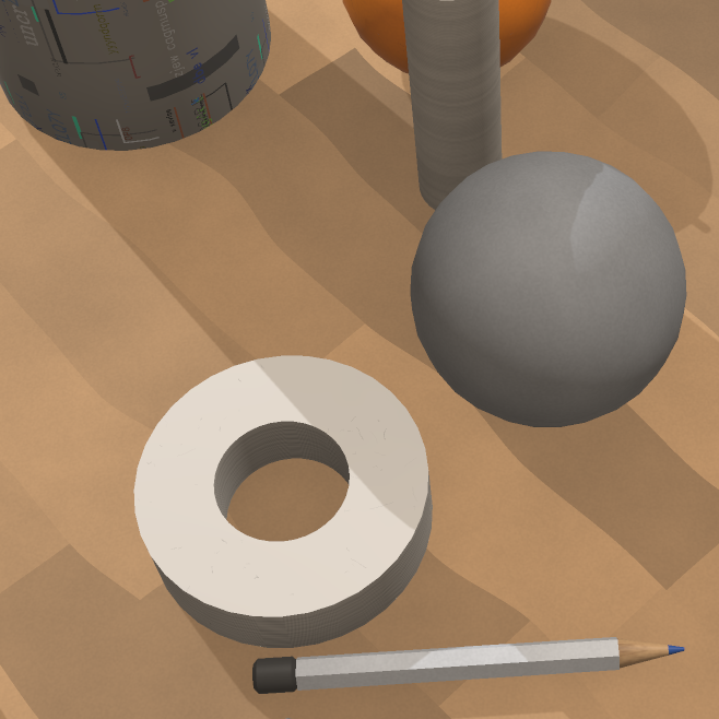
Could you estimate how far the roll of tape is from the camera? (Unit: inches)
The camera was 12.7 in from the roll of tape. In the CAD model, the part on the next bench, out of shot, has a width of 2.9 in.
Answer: 12.7 in
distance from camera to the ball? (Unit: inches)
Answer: 11.6 in
